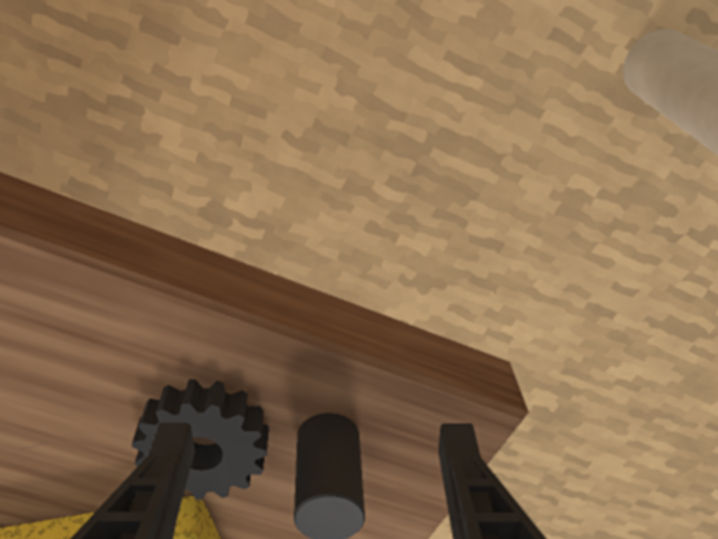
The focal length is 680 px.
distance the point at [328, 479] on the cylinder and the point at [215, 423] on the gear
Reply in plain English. From the point at [328, 479] on the cylinder to the point at [215, 423] on the gear it is 4 cm.
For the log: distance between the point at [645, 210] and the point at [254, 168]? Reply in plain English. Between the point at [645, 210] and the point at [254, 168], the distance is 58 cm.
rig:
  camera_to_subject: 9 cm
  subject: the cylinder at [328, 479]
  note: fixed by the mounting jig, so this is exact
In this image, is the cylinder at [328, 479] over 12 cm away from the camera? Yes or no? no
